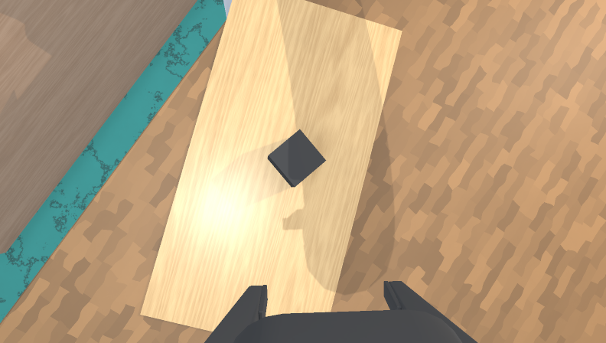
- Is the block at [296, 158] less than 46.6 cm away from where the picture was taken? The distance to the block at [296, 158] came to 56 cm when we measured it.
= no
